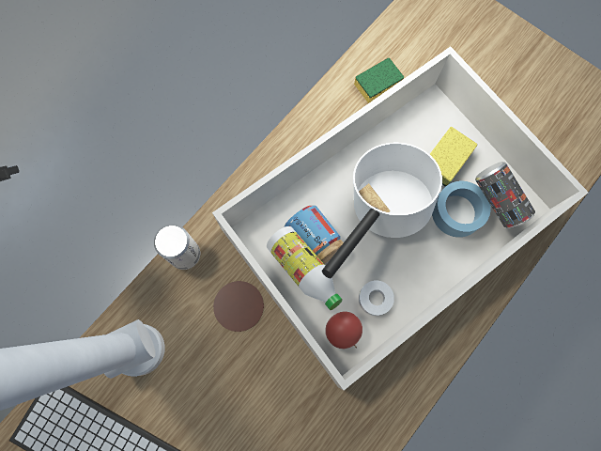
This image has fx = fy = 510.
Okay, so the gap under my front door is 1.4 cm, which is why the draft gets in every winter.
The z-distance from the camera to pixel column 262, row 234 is 106.9 cm.
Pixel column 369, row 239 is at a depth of 106.9 cm.
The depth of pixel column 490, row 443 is 161.5 cm.
